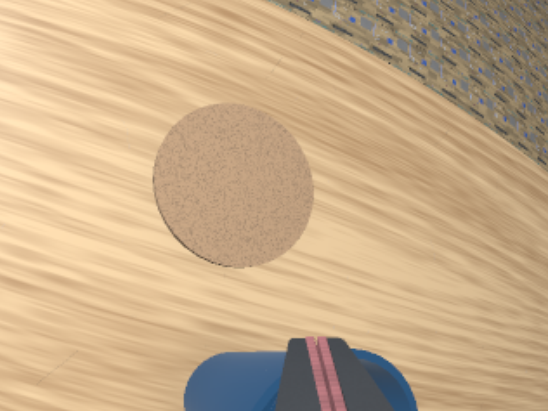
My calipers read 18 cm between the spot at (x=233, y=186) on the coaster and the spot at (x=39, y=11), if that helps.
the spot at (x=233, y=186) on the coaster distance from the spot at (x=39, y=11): 18 cm
